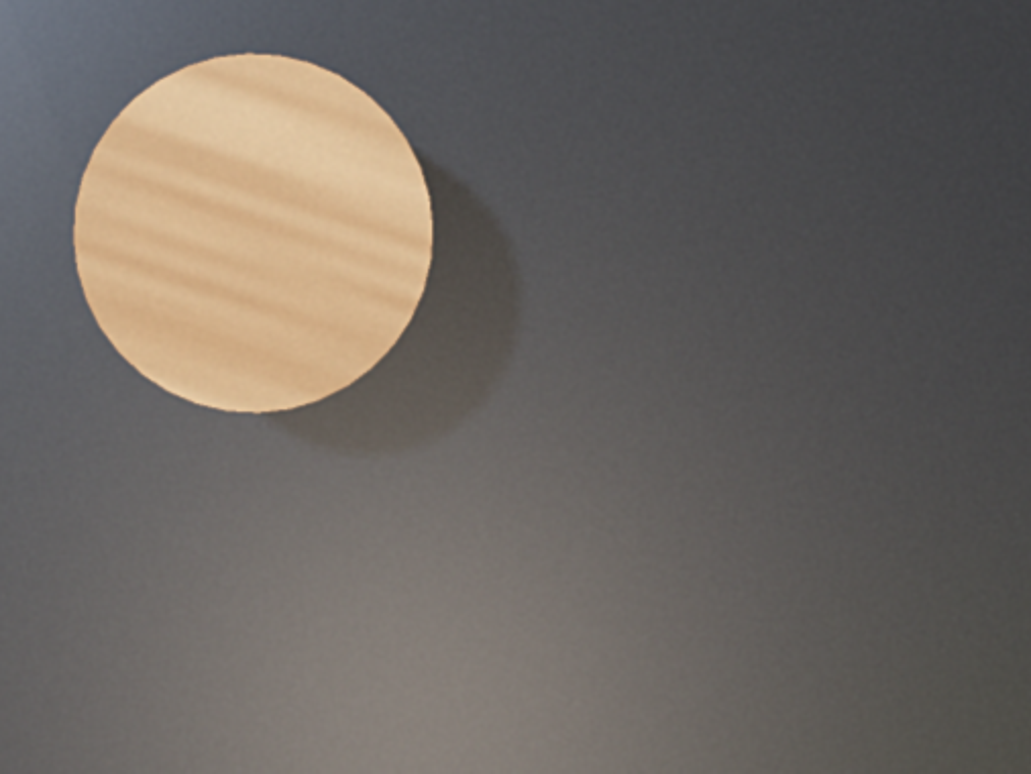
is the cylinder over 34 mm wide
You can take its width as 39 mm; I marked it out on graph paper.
yes
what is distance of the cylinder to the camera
195 mm
